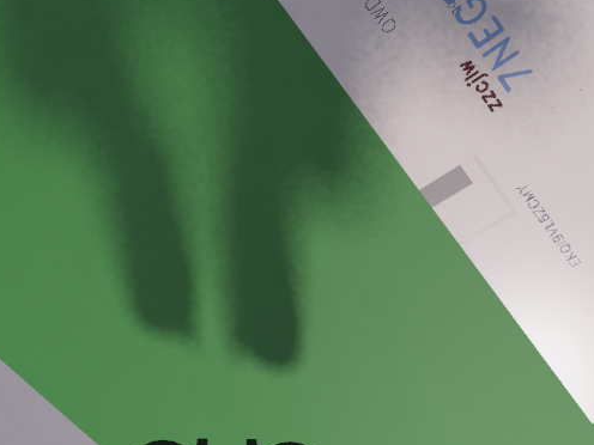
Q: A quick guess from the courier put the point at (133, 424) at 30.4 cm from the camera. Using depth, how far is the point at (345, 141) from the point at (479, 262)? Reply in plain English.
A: It's about 2.8 cm.
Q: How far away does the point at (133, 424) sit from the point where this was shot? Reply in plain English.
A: About 13.1 cm from the camera.
